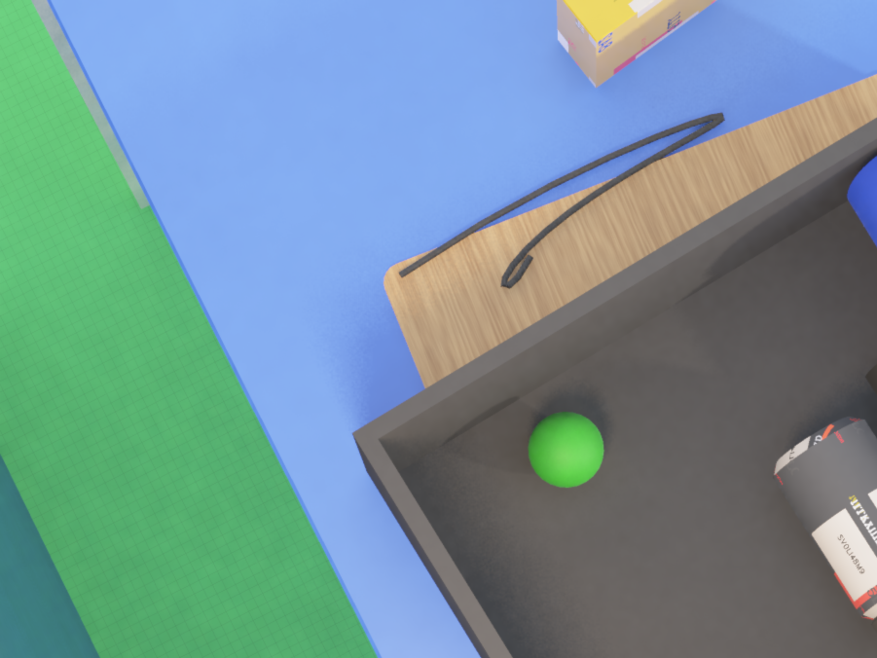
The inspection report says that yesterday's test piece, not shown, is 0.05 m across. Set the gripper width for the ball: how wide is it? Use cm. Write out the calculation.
Distance from the camera ≈ 188.0 cm
Edge pixels: (529, 449), (602, 449)
Size in the image = 602 − 529 = 73 px
Focal length ≈ 3350 px
Physical size = distance from the camera × size in the image ÷ focal length = 188.0 × 73 ÷ 3350 = 4.1 cm
